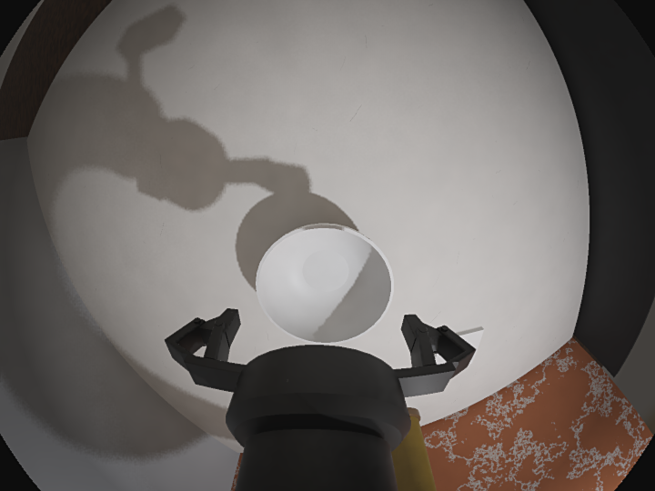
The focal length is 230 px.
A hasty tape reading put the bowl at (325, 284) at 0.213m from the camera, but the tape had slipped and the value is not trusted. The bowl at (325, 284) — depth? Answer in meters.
0.283
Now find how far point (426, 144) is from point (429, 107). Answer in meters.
0.044
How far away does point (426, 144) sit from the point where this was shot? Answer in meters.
0.228
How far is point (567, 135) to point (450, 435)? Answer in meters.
0.652
